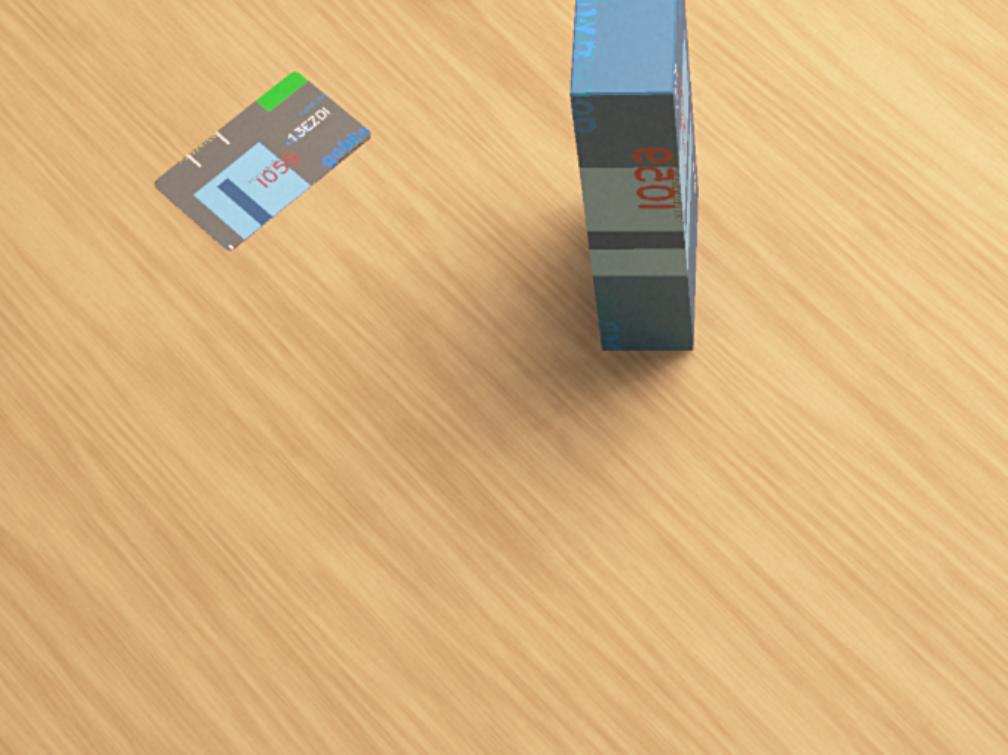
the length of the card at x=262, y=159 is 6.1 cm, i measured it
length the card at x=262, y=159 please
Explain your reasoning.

Physical size ≈ 6.1 cm (your figure)
So the length is 6.1 cm.
